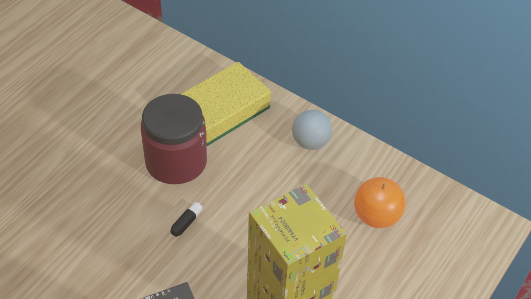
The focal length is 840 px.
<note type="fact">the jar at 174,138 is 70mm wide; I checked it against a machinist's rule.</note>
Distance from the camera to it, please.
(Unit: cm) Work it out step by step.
Real span: about 7.0 cm (from the question)
Edges: (142, 140), (205, 137)
Span in pixels = sqrt((205 - 142)^2 + (140 - 137)^2) = 63 px
Distance = focal length * real span / span in pixels = 840 * 7.0 / 63 = 93.3 cm
